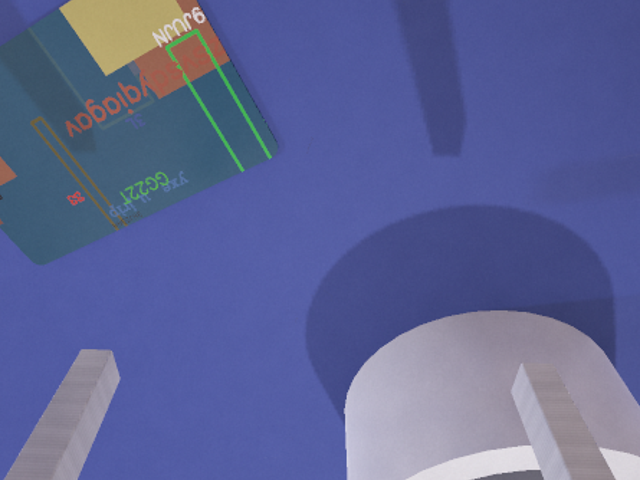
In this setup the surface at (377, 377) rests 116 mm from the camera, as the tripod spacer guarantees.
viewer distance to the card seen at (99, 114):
90 mm
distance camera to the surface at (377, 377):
116 mm
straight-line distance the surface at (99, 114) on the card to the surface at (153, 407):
81 mm
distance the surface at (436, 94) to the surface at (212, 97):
40 mm
